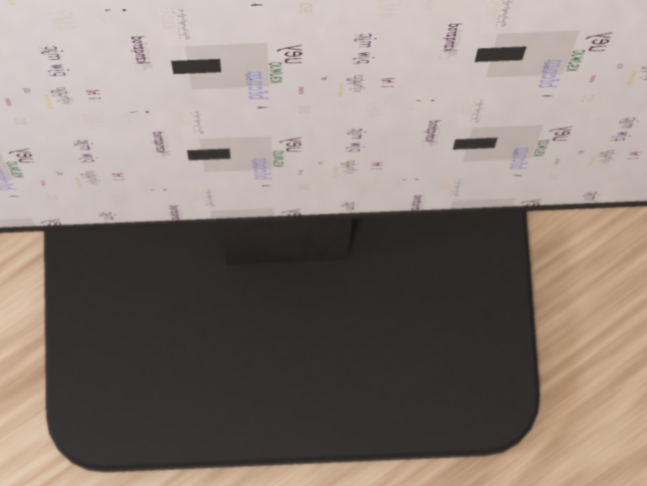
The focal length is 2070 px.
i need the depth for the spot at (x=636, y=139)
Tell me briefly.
Estimated at 29.1 inches.
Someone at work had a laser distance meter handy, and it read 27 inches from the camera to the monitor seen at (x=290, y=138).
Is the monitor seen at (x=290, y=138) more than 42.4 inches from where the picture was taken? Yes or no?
No.
